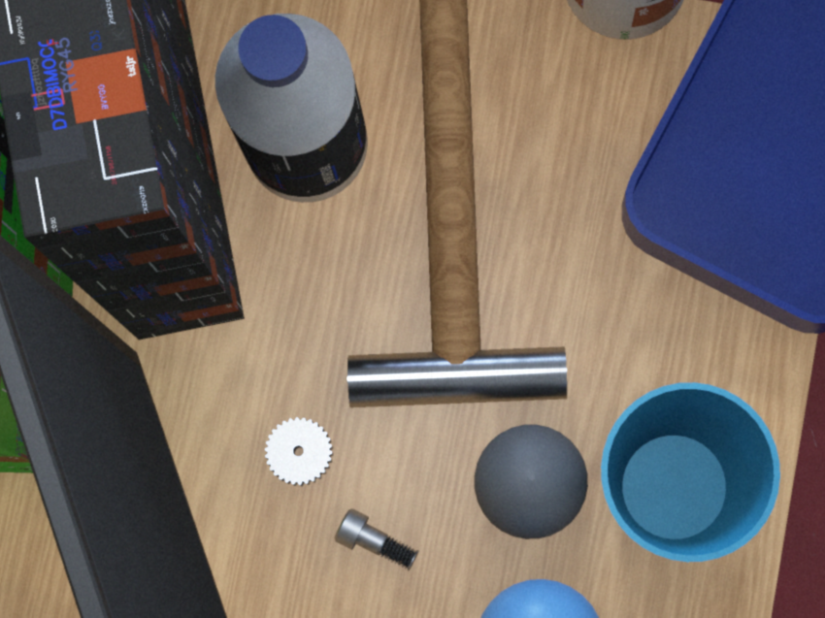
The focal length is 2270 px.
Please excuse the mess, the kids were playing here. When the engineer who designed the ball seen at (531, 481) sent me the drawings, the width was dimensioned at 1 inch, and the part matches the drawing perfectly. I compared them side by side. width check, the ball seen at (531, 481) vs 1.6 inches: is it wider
no

